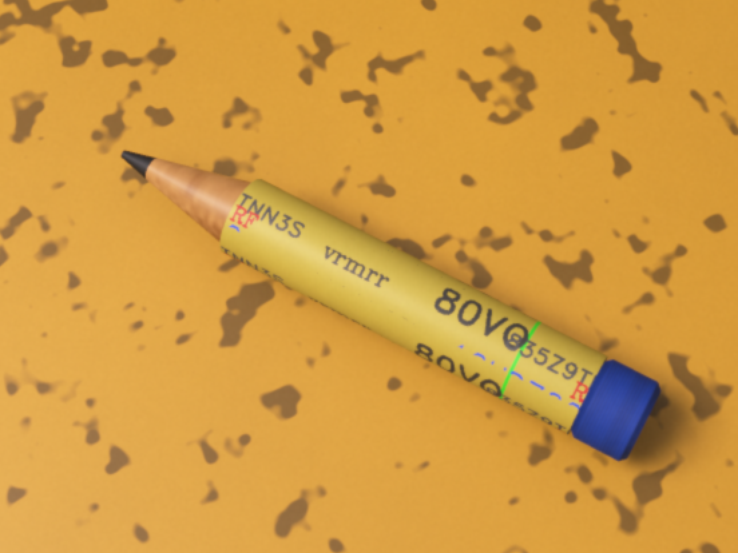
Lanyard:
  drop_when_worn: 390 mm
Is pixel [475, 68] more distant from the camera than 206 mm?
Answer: Yep.
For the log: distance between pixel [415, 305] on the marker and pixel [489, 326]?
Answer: 12 mm.
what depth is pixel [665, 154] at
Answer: 249 mm.
